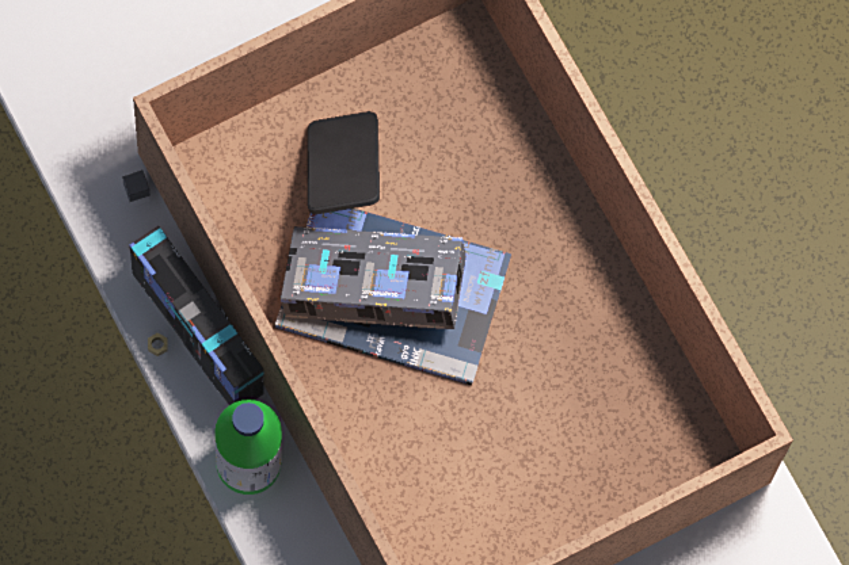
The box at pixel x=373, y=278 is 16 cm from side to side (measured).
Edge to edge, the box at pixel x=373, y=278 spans 16 cm.
